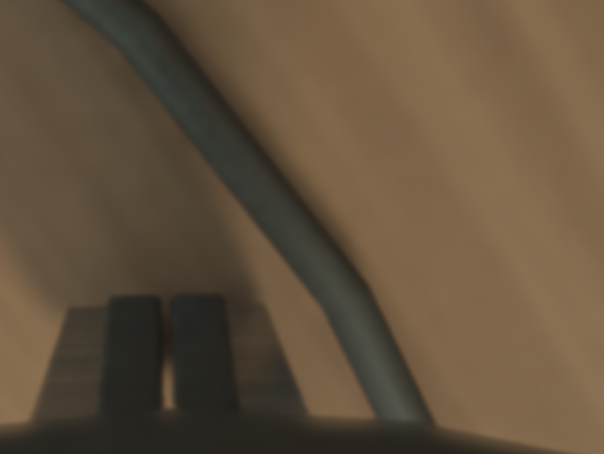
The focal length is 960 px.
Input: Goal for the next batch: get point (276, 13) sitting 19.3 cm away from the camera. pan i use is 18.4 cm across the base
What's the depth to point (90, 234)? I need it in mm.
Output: about 107 millimeters
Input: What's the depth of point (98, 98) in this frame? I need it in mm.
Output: about 100 millimeters
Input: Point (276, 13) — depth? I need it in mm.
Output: about 95 millimeters
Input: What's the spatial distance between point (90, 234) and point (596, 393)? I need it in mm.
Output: about 56 millimeters
